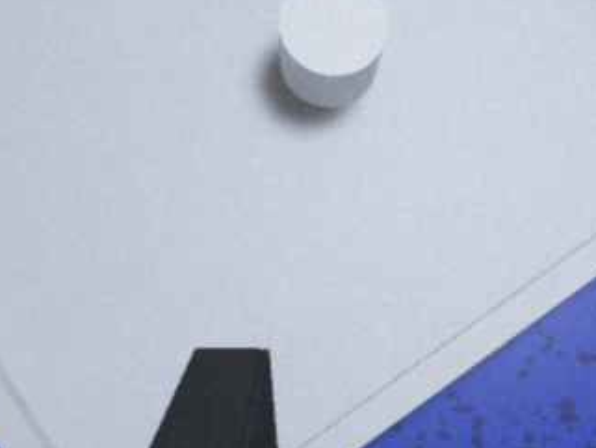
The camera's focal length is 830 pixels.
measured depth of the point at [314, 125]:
18.6 cm
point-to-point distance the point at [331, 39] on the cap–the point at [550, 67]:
5.6 cm
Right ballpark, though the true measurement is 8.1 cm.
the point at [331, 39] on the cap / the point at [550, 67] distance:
8.1 cm
